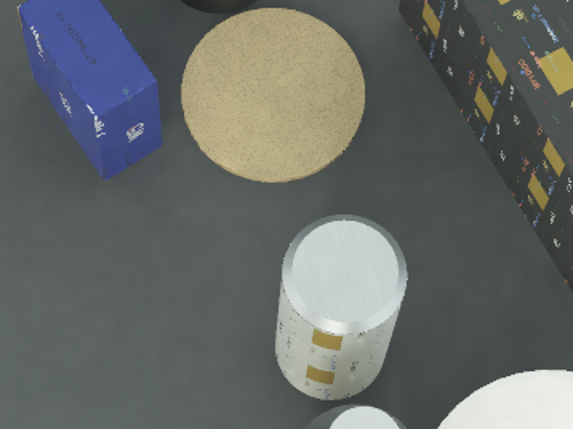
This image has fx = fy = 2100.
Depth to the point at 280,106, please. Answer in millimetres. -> 1049
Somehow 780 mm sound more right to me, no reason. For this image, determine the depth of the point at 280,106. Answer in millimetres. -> 1049
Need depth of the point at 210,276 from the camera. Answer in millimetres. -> 1025
